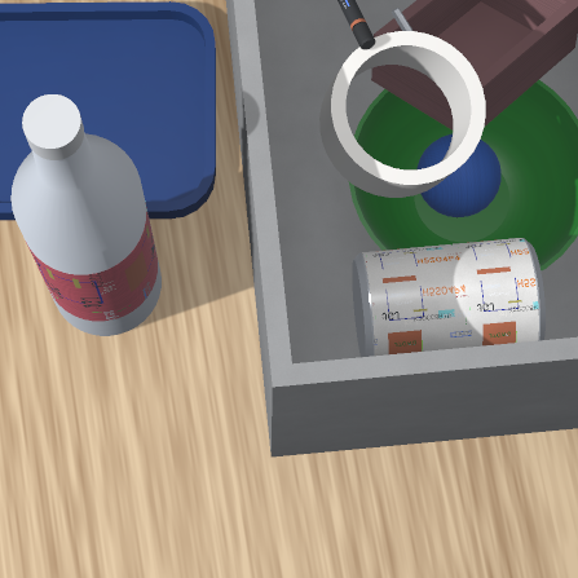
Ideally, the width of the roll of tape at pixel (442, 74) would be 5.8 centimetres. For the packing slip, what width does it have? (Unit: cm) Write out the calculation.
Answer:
Depth ≈ 98.6 cm
Opposite edges: (337, 167), (466, 59)
Apparent size = √((466 - 337)² + (167 - 59)²) = 168 px
Focal length ≈ 1630 px
True size = depth · apparent size / focal length = 98.6 · 168 / 1630 = 10.2 cm
